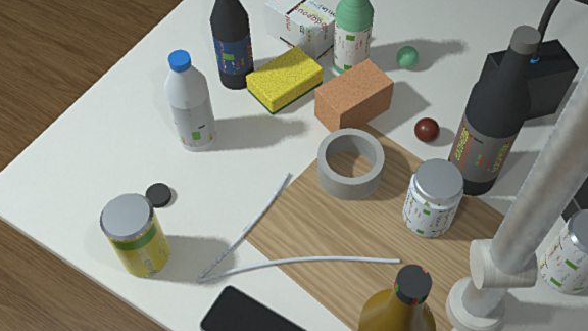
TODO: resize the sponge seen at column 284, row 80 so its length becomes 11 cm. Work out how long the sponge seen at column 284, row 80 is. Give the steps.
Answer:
Distance from the camera ≈ 99.9 cm
Edges: (255, 98), (313, 60)
Size in pixels = √((313 - 255)² + (98 - 60)²) = 69 px
Focal length ≈ 600 px
Actual size = distance from the camera · size in pixels / focal length = 99.9 · 69 / 600 = 11.5 cm
